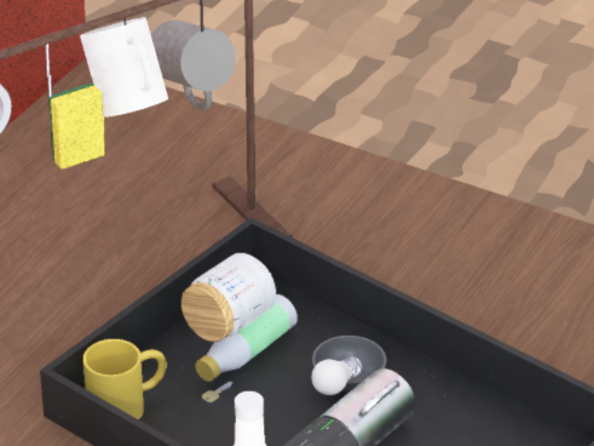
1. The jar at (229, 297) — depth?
around 2.95 m
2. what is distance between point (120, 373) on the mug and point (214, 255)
around 0.28 m
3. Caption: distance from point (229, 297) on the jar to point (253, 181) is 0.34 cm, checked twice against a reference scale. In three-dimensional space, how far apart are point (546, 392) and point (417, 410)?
around 0.16 m
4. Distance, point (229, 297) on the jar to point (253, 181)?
I think there's been a mix-up: it looks like 0.34 m, not 0.34 cm.
